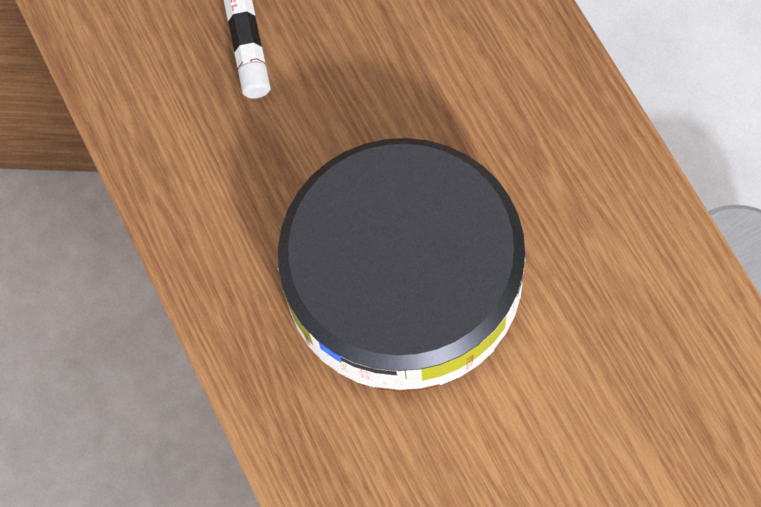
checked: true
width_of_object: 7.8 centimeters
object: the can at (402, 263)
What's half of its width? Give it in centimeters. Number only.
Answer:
3.9
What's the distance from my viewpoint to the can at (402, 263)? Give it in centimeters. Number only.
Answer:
47.5
